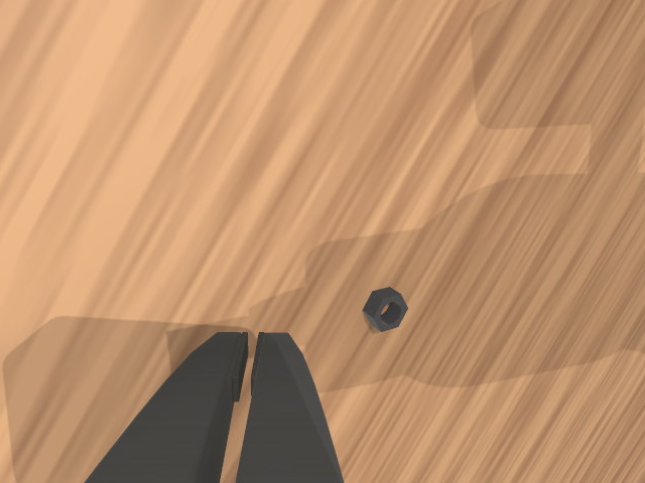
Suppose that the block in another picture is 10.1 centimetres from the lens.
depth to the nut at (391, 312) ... 13.8 centimetres
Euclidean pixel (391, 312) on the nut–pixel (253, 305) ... 3.9 centimetres
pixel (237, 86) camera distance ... 10 centimetres
